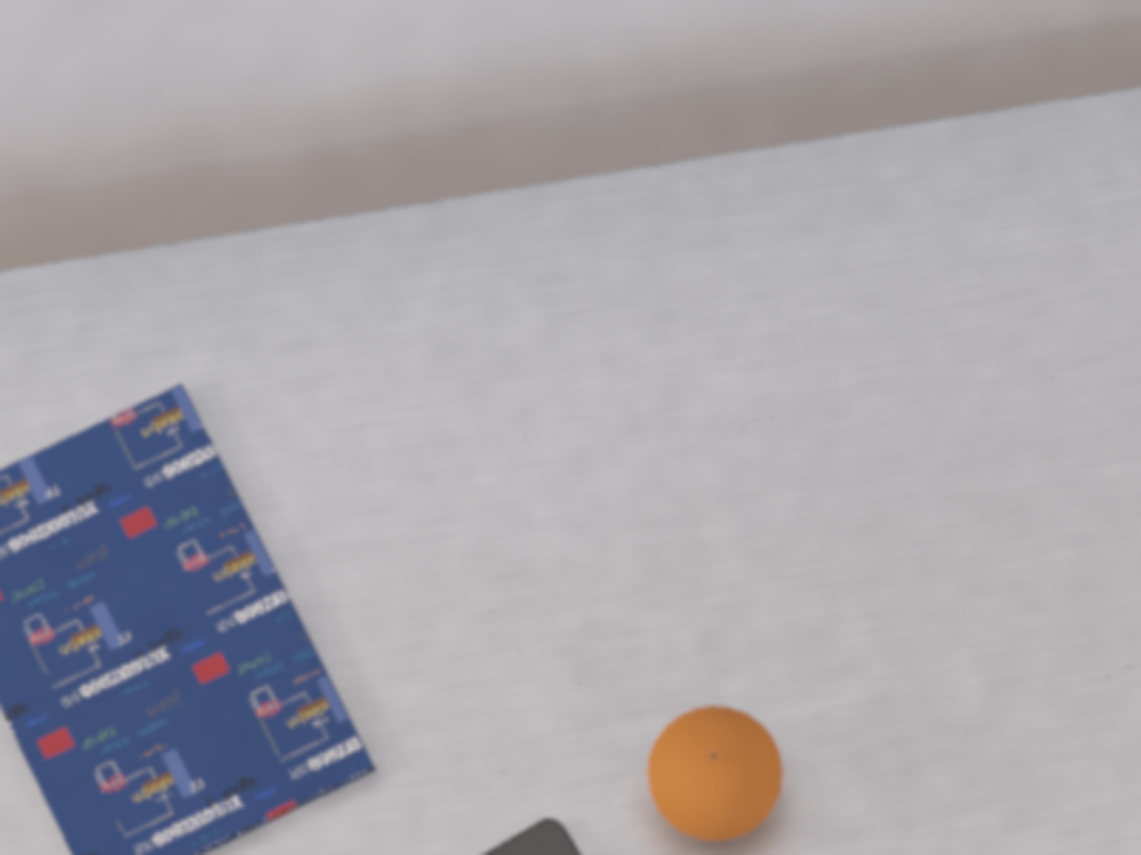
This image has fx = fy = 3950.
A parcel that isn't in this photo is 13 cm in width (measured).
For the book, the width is 17 cm.
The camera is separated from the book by 217 cm.
